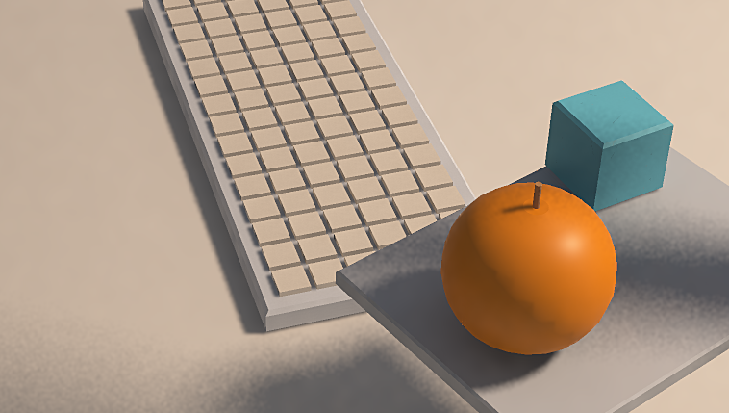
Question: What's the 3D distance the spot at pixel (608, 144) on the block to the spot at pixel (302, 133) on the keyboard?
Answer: around 27.7 centimeters

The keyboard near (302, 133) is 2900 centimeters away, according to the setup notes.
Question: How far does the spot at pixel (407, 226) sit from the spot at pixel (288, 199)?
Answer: around 6.5 centimeters

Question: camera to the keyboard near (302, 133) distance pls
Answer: Roughly 84.6 centimeters. The 2900 centimeters figure must have the wrong number or unit.

